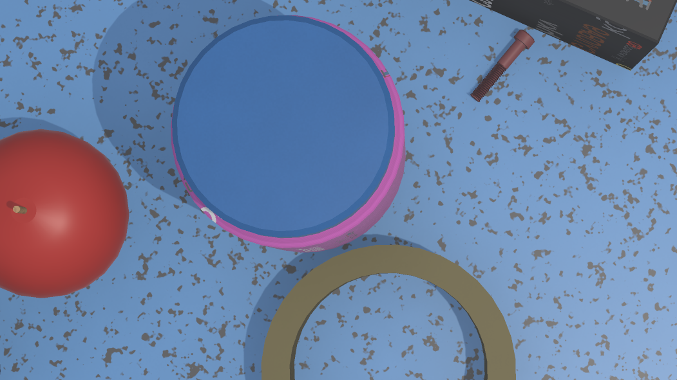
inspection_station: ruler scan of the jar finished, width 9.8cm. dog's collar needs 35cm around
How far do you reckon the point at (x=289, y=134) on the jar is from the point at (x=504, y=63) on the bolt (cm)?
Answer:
I get 17.1 centimetres.
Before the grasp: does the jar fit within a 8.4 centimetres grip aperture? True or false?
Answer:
false
